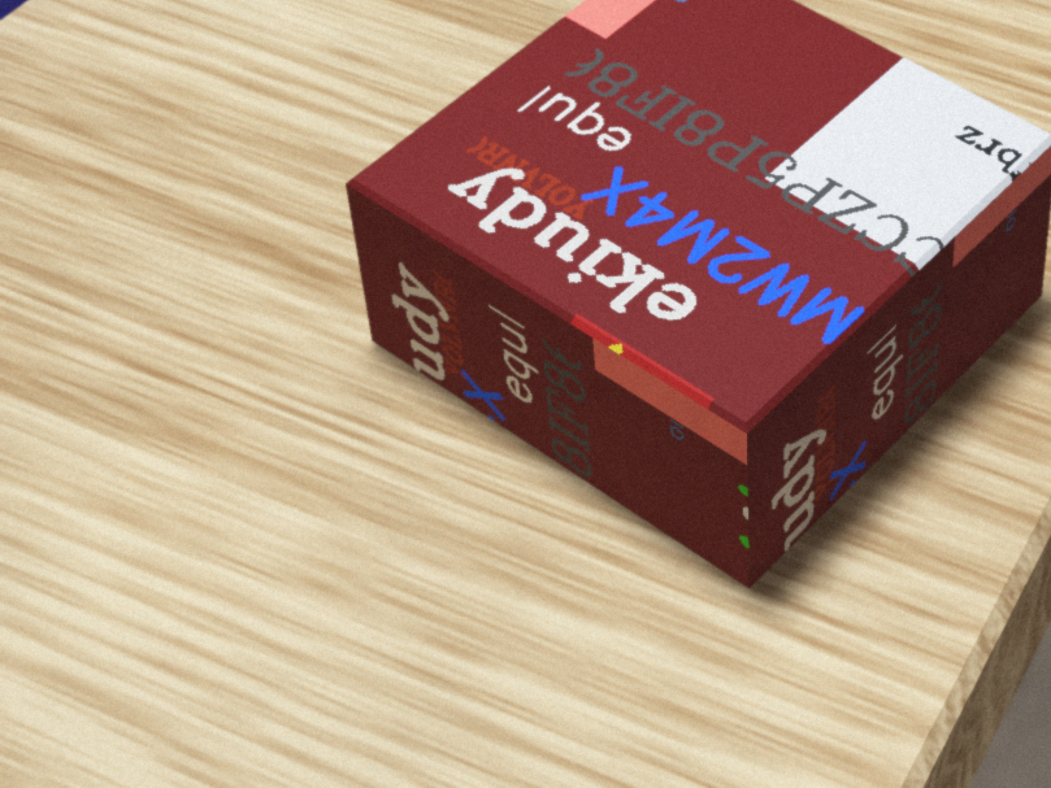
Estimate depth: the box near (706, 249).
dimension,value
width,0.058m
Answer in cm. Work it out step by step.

Physical span ≈ 5.8 cm (your figure)
Edge pixels: (477, 83), (945, 390)
Apparent span = sqrt((945 - 477)^2 + (390 - 83)^2) = 560 px
Focal length ≈ 2600 px
Depth = focal length * physical span / apparent span = 2600 * 5.8 / 560 = 26.9 cm
